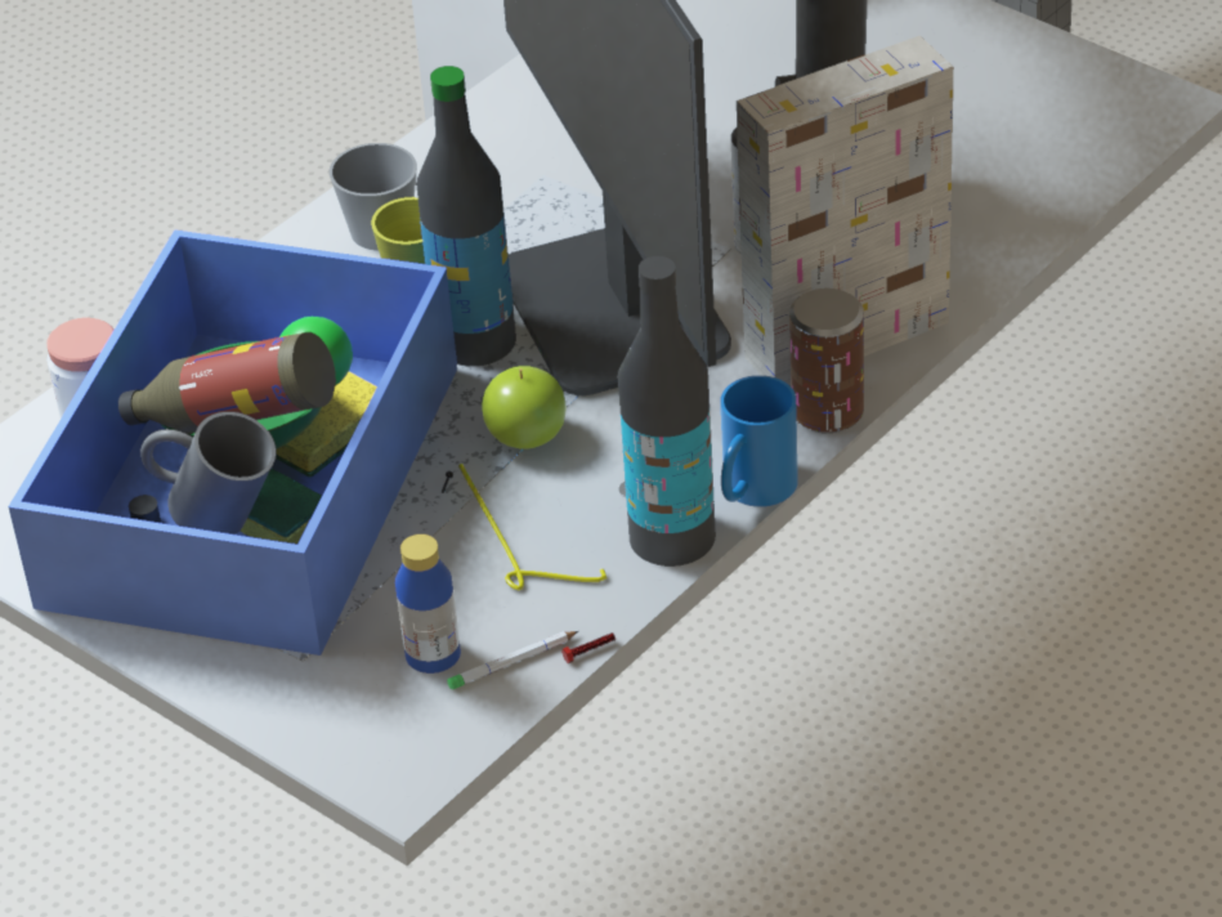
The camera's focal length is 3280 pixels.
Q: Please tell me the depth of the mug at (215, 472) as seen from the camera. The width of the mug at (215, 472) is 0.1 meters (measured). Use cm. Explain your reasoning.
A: Physical size = 10.0 cm (given)
Edges: (170, 491), (273, 459)
Size in pixels = √((273 - 170)² + (491 - 459)²) = 108 px
Depth = focal length · physical size / size in pixels = 3280 · 10.0 / 108 = 303.7 cm
